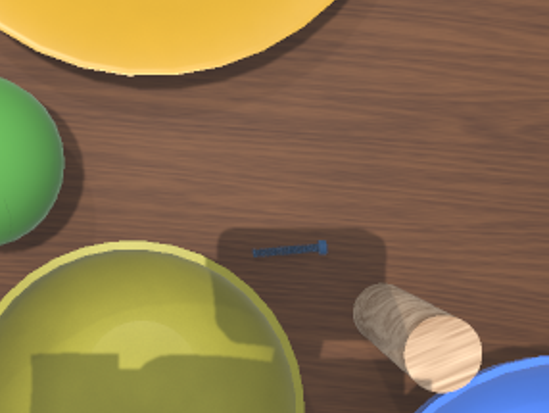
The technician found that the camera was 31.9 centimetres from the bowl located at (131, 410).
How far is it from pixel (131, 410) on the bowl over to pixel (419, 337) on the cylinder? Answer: about 15.4 centimetres
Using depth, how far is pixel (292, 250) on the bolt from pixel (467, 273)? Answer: about 9.3 centimetres
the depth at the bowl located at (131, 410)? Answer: 31.9 centimetres
